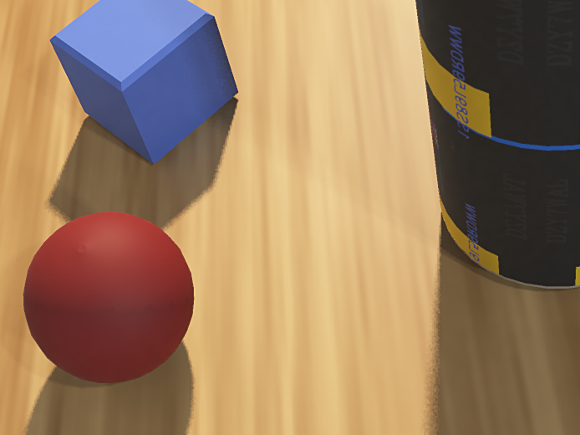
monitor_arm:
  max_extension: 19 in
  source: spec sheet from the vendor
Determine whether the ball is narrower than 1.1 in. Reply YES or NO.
NO
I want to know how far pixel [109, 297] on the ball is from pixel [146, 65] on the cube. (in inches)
2.9 in
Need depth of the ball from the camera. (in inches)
9.1 in
